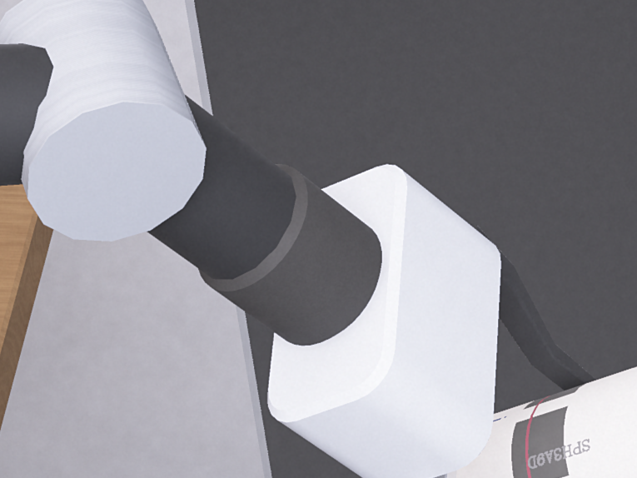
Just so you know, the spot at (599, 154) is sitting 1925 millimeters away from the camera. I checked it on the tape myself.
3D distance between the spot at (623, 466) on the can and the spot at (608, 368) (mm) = 1103
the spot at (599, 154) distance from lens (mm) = 1925
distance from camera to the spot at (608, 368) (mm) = 1779
